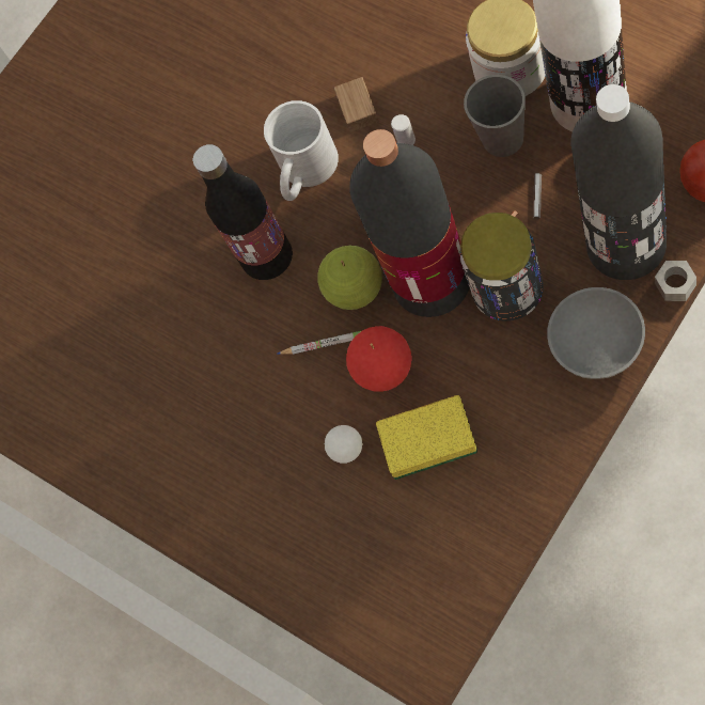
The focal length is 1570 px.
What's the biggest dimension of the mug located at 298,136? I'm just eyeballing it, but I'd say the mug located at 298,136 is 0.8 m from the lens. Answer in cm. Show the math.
Distance from the camera ≈ 176.6 cm
Opposite edges: (288, 101), (313, 184)
Span in pixels = √((313 - 288)² + (184 - 101)²) = 87 px
Physical span = distance from the camera · span in pixels / focal length = 176.6 · 87 / 1570 = 9.8 cm
